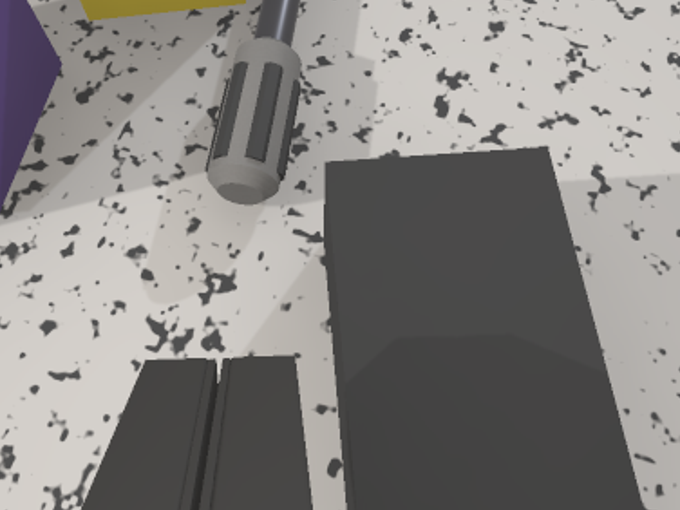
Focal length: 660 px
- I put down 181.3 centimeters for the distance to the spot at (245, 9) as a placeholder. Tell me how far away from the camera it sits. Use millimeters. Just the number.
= 177
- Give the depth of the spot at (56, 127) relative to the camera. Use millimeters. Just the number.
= 161
